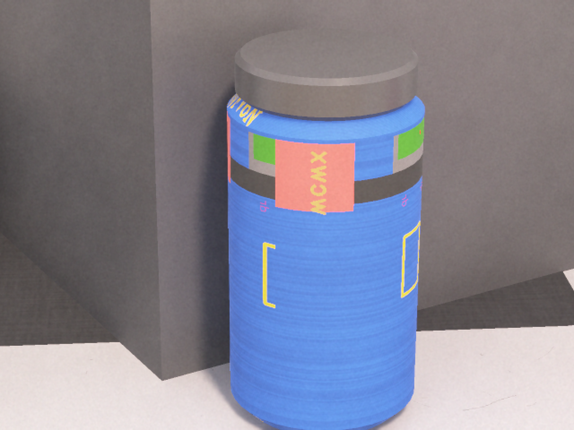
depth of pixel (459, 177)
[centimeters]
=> Estimated at 66.6 cm.
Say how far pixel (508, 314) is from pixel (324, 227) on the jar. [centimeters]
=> approx 15.8 cm
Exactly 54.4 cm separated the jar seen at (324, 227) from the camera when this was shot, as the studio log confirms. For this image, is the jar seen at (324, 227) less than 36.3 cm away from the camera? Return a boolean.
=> False
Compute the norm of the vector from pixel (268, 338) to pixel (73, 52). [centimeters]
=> I get 14.9 cm.
